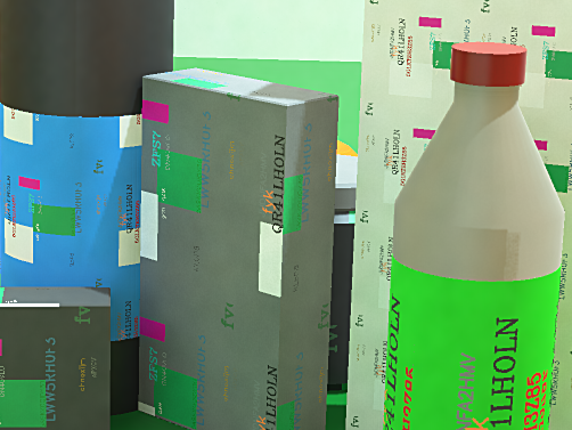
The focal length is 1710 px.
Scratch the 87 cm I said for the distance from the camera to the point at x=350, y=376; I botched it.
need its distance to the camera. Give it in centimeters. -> approx. 83.2cm
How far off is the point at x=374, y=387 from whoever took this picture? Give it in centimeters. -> approx. 83cm
